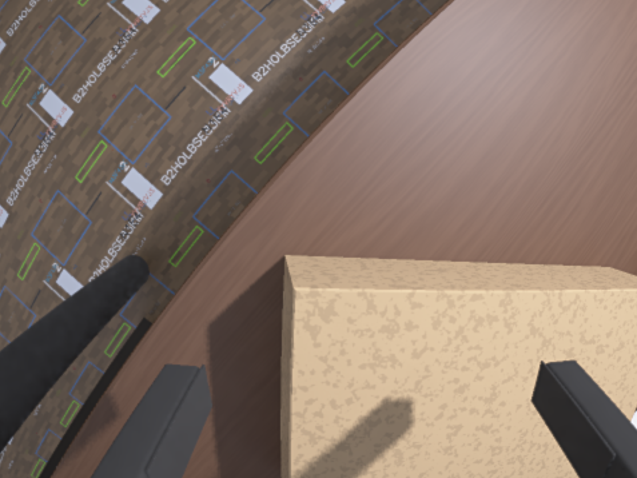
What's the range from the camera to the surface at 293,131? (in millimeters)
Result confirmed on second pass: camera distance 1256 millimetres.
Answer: 1256 millimetres.
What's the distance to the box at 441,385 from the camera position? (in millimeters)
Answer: 194 millimetres.
